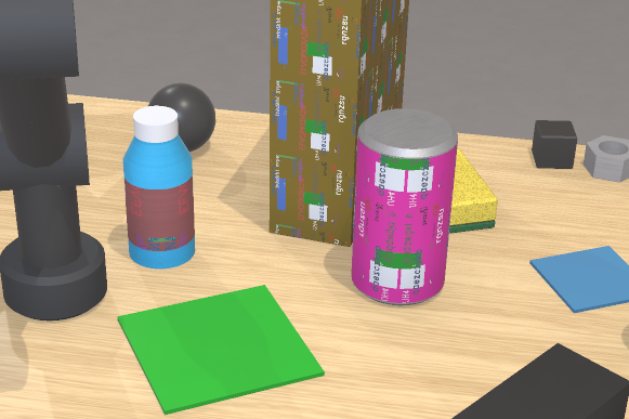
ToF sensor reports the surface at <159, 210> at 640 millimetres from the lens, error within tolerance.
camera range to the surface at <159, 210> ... 640 millimetres
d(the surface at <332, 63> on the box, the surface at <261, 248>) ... 110 millimetres
